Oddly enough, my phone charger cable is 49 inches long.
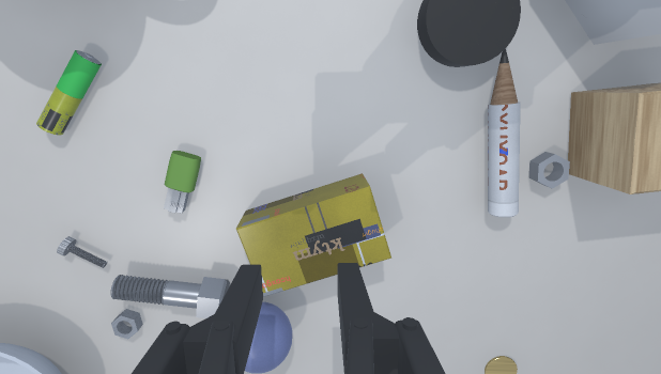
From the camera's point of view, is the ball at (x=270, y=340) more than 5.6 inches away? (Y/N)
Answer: Y
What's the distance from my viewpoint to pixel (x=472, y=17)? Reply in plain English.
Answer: The distance from the camera to pixel (x=472, y=17) is 8 inches.
